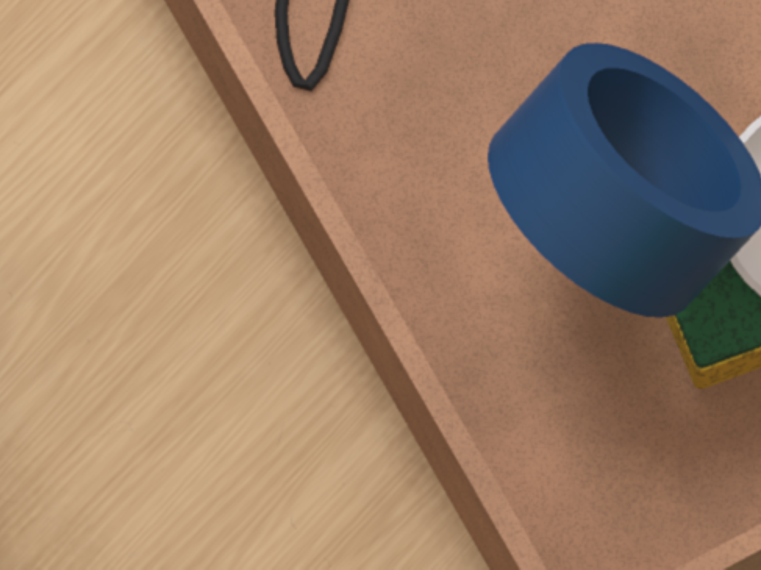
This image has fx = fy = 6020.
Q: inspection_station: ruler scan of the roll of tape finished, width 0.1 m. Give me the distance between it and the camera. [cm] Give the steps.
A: Actual size = 10.0 cm, as given
Edges: (532, 92), (721, 268)
Size in the image = √((721 − 532)² + (268 − 92)²) = 258 px
Depth = focal length × actual size / size in the image = 6020 × 10.0 / 258 = 233.3 cm
